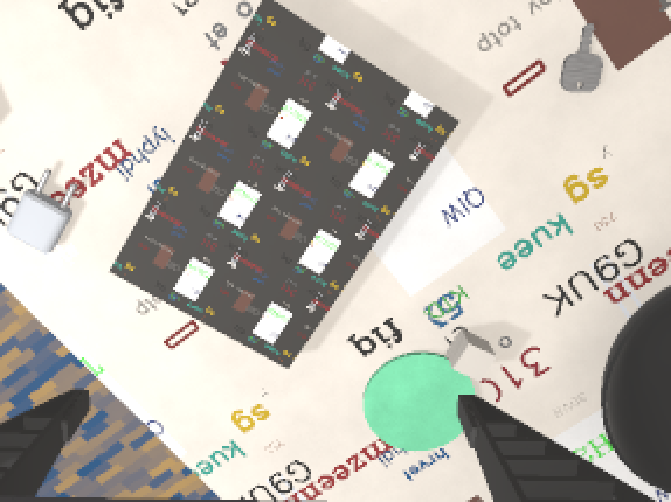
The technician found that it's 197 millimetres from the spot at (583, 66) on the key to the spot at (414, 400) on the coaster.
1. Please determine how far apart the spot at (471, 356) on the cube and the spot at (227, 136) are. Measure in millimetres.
169
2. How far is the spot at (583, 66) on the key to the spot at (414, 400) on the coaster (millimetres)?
197
